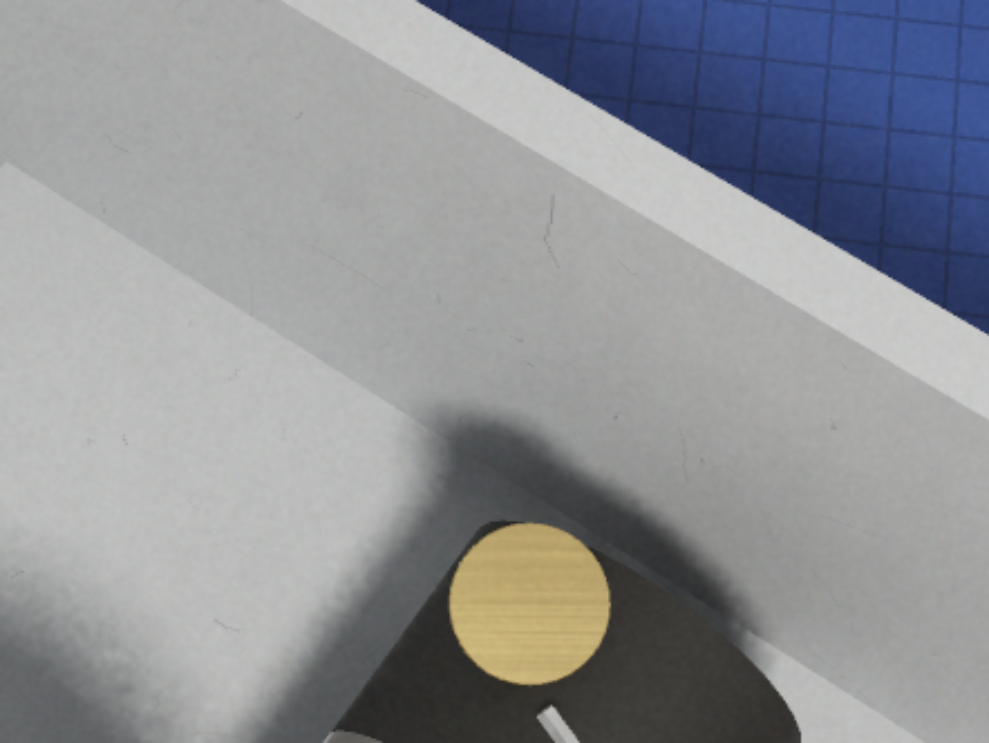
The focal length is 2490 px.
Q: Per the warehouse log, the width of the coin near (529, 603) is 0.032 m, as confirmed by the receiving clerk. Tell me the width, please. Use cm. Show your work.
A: Actual span = 3.2 cm (from the question)
There's nothing to calculate: the width is 3.2 cm.
